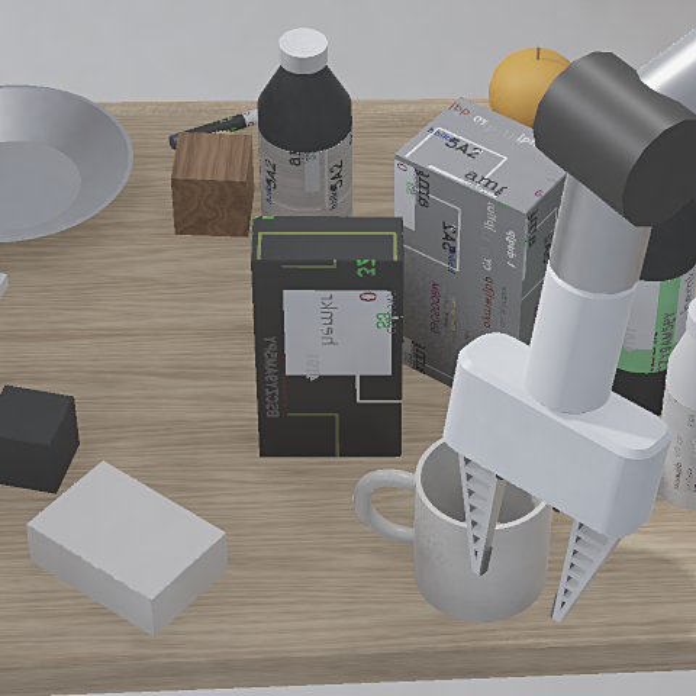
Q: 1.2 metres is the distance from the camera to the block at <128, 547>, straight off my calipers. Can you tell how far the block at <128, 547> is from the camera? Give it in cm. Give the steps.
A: Distance = 120.0 cm (given)
So the depth is 120.0 cm.
